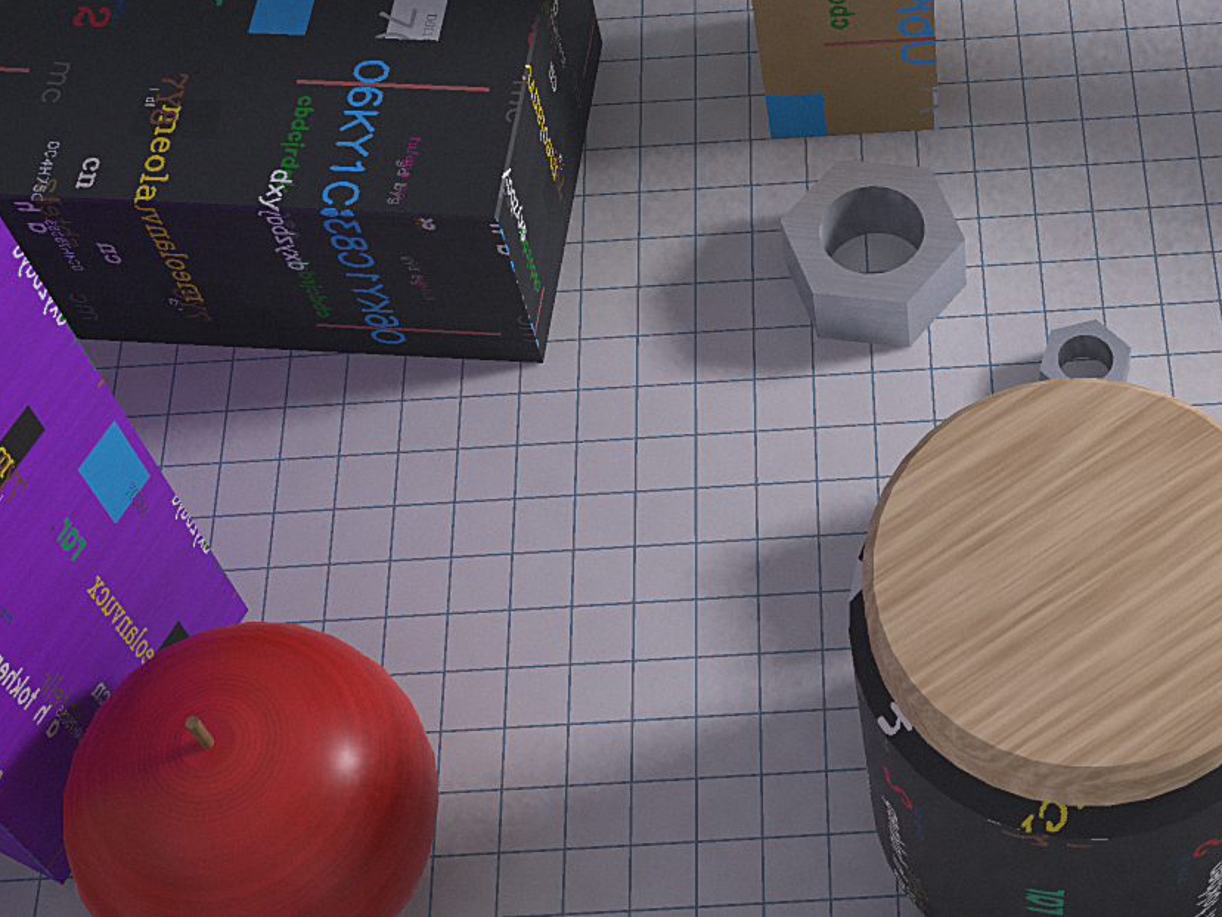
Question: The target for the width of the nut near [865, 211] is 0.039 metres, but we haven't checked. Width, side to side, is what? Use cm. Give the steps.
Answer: Distance ≈ 56.4 cm
Endpoints: (784, 244), (964, 261)
Apparent size = √((964 − 784)² + (261 − 244)²) = 181 px
Focal length ≈ 2390 px
Actual size = distance × apparent size ÷ focal length = 56.4 × 181 ÷ 2390 = 4.3 cm
